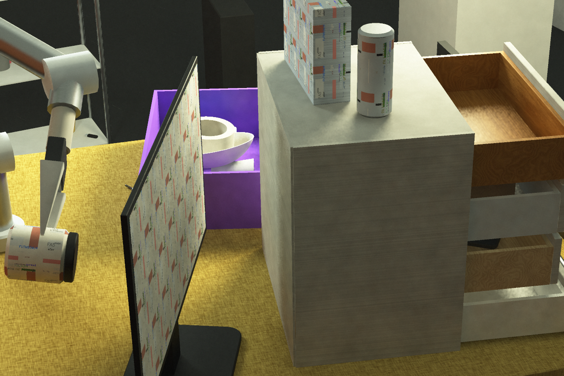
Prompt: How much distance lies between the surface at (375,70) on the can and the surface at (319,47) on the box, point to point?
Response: 0.1 m.

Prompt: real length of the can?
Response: 0.14 m.

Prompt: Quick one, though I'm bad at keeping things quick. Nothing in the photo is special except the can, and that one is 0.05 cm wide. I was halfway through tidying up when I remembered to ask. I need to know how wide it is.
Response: About 0.05 m, going by the photo. Is 0.05 cm a typo?

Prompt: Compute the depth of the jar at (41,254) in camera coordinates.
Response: 1.82 m.

